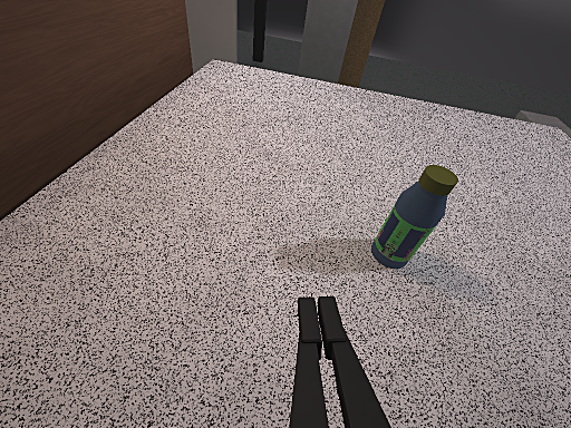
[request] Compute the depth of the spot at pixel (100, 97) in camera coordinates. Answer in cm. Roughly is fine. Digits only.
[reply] 48
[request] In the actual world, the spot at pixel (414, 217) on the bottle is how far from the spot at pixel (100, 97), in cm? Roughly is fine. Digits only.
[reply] 55
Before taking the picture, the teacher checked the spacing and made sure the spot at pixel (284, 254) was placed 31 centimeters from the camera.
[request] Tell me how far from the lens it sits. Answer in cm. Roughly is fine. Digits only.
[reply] 31
